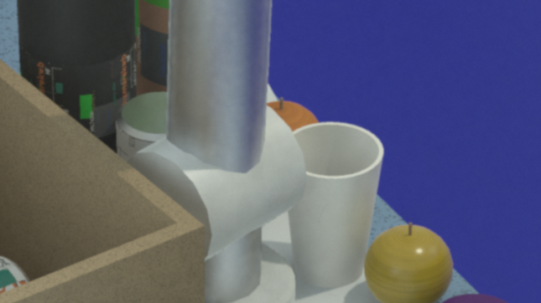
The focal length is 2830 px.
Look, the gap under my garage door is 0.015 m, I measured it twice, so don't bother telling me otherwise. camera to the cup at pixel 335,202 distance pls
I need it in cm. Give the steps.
True span ≈ 12.3 cm
Edge pixels: (328, 287), (339, 123)
Span in pixels = √((339 − 328)² + (287 − 123)²) = 164 px
Depth = focal length × true span / span in pixels = 2830 × 12.3 / 164 = 212.2 cm
